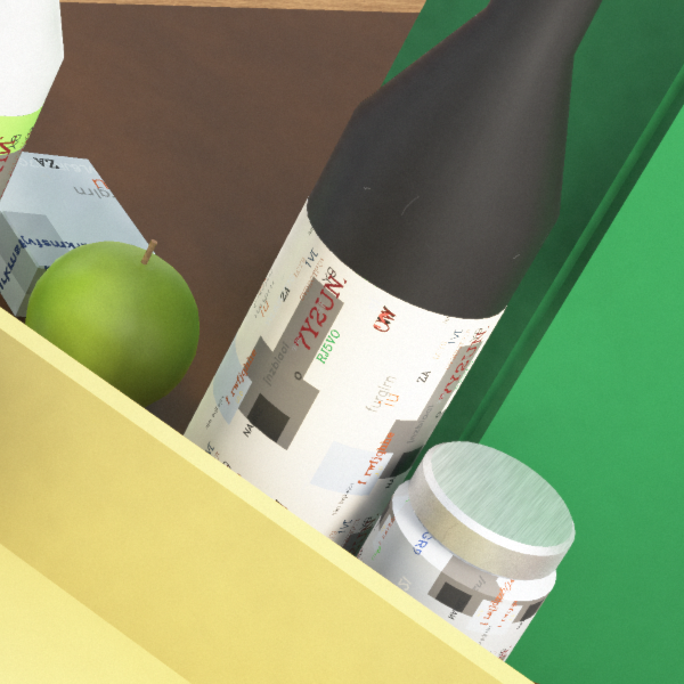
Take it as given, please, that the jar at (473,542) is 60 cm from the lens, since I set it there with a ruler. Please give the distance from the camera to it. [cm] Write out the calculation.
Depth = 60.0 cm (from the question)
So the depth is 60.0 cm.
